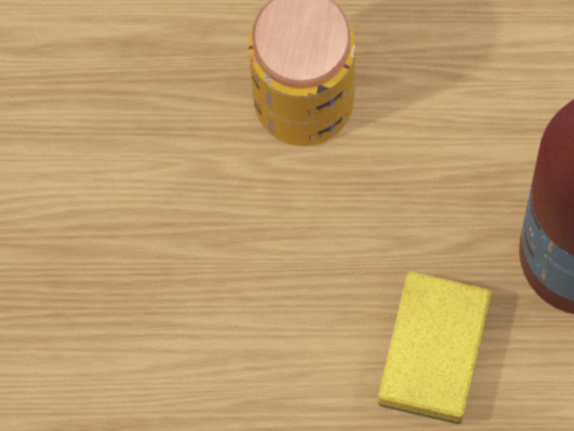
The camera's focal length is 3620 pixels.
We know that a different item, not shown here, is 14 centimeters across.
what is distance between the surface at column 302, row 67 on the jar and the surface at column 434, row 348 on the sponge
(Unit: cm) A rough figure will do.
21 centimeters
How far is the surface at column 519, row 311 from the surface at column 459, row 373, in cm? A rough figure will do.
7 centimeters
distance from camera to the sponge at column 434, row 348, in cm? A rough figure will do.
232 centimeters
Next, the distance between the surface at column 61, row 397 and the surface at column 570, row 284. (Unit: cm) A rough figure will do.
34 centimeters
